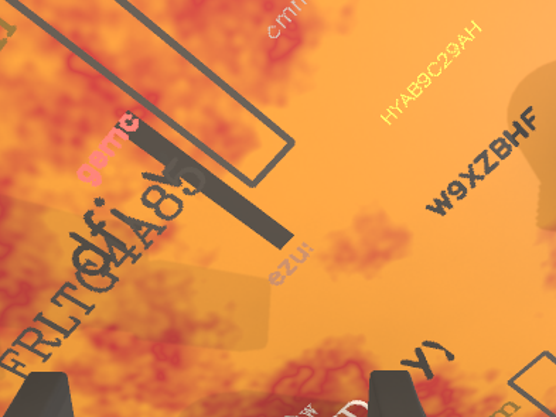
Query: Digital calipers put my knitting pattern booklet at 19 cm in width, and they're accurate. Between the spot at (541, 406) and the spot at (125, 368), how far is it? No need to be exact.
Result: 11 cm
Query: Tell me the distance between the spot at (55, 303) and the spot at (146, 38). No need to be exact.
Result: 6 cm
